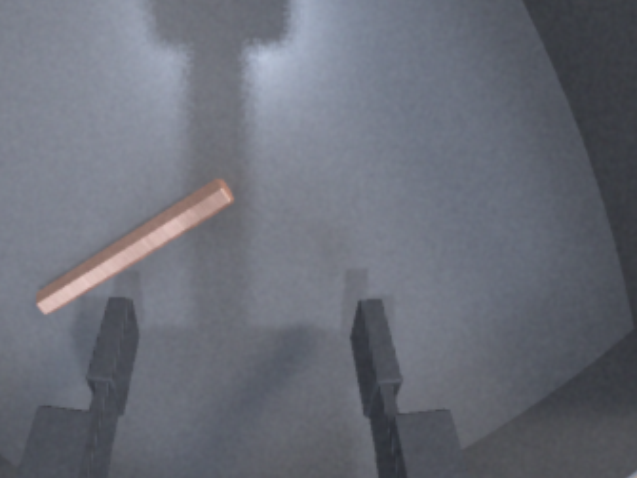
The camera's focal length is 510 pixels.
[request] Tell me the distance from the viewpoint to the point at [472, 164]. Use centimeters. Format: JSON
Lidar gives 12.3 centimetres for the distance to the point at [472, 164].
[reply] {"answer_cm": 12.3}
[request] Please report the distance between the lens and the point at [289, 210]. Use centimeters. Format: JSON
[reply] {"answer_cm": 12}
